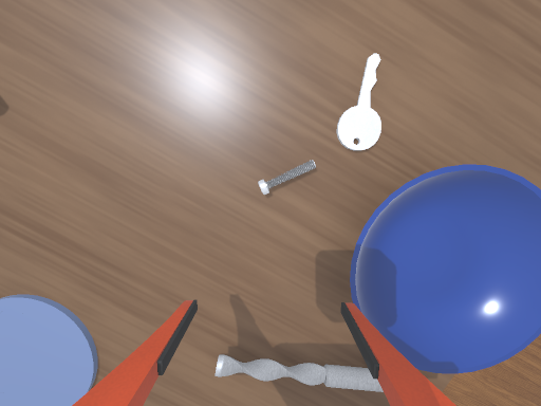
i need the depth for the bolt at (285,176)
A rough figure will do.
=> 14 cm.
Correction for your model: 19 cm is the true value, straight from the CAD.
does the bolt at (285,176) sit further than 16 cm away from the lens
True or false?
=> True.
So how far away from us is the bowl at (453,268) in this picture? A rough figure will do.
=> 20 cm.
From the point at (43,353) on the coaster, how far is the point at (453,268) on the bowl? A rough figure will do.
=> 38 cm.
